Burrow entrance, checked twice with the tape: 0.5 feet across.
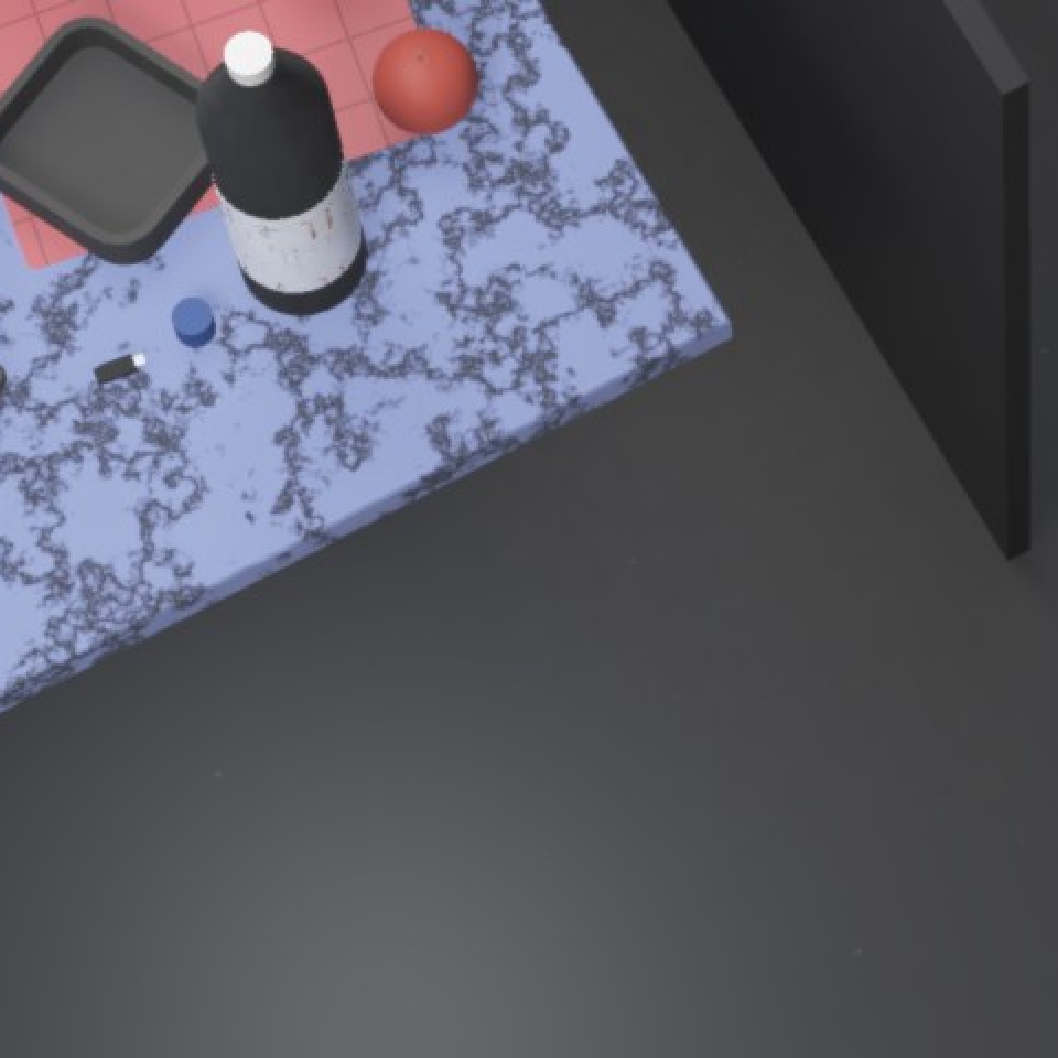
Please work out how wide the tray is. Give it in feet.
0.5 feet
